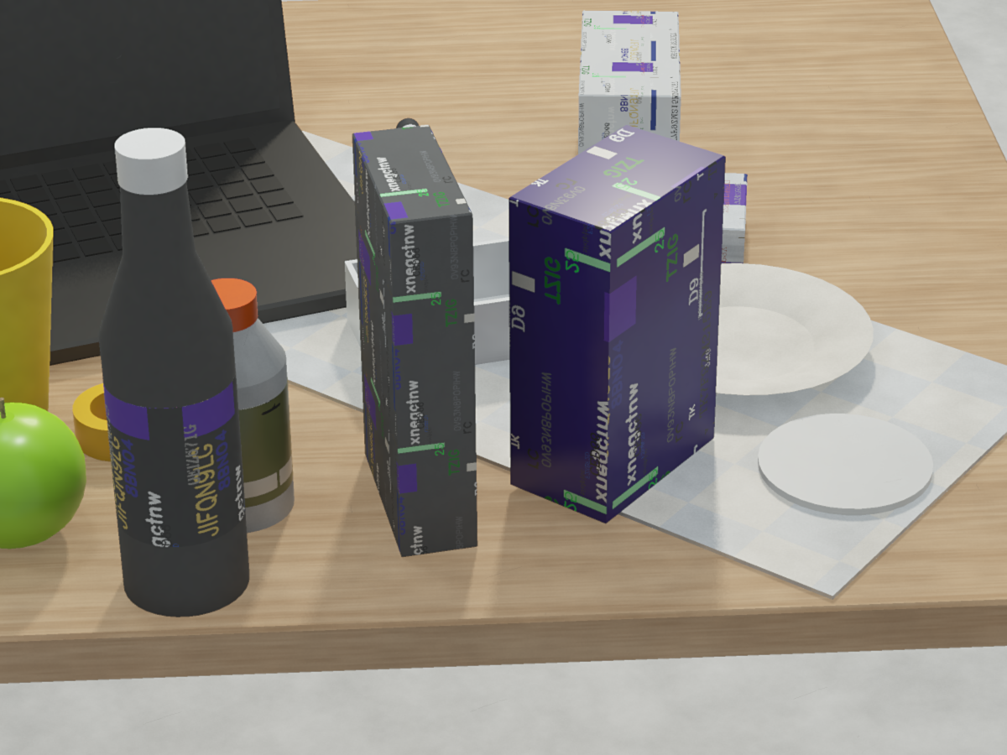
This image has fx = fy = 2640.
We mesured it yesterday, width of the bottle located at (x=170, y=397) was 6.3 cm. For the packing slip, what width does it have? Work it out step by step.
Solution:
Actual size ≈ 6.3 cm (your figure)
No estimate is needed, so the answer is 6.3 cm.
